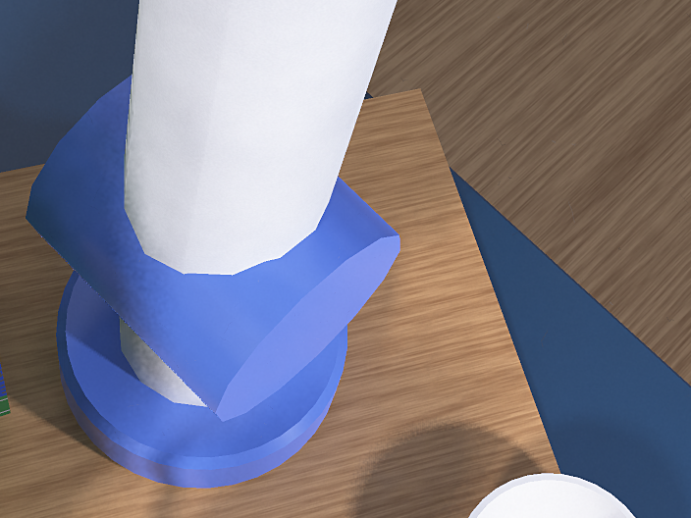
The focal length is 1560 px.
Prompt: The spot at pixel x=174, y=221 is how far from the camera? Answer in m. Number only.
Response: 0.509

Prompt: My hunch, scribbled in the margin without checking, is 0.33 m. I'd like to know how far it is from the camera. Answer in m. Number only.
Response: 0.509

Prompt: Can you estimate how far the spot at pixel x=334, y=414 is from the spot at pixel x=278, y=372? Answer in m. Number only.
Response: 0.114

